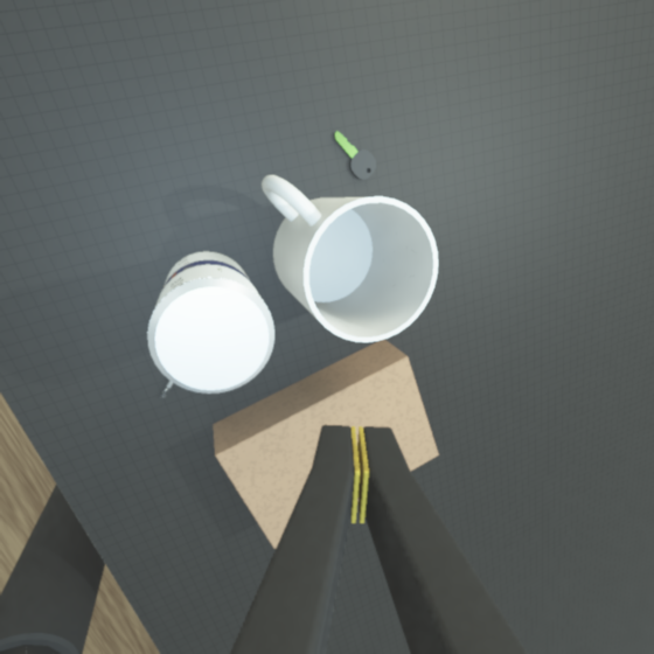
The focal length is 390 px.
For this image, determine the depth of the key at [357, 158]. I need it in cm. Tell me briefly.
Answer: About 31.7 cm.
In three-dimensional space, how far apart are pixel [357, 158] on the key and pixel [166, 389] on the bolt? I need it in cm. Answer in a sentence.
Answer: They're about 25 cm apart.
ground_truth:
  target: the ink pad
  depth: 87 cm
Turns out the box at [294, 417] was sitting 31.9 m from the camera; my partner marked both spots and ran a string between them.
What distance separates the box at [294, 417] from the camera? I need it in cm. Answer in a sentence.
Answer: That 31.9 m doesn't fit this picture. I'd estimate 31.9 cm.
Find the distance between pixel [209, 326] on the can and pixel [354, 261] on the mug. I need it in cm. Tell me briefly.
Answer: About 17.4 cm apart.
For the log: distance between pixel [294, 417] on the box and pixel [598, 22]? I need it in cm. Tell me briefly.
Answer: Approximately 44.7 cm.
